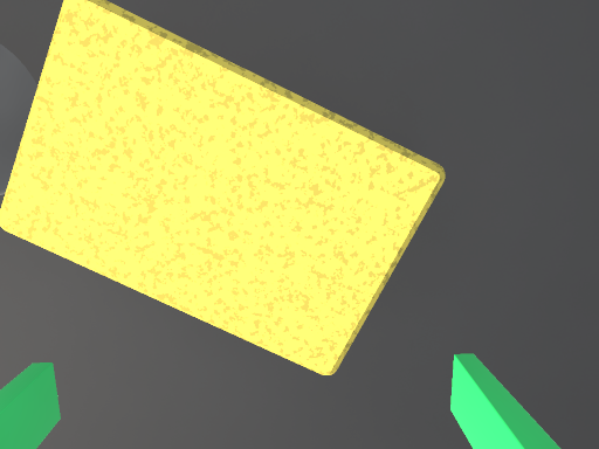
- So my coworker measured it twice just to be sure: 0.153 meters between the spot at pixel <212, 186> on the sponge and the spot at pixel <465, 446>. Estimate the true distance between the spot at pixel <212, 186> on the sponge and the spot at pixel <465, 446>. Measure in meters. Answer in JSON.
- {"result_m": 0.153}
